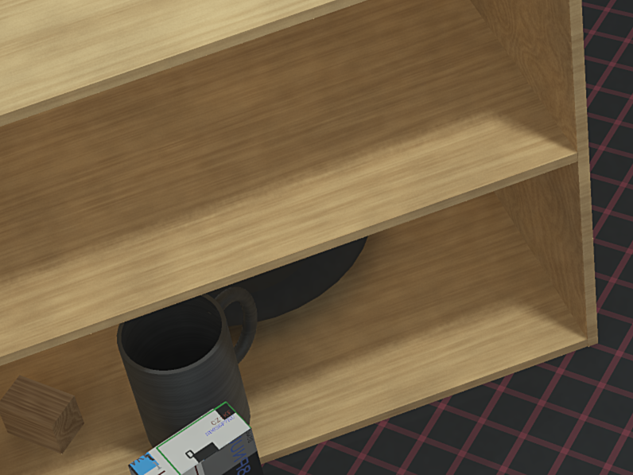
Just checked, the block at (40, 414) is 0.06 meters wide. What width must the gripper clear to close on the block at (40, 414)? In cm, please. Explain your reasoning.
Actual span = 6.0 cm (given)
Answer: 6.0 cm
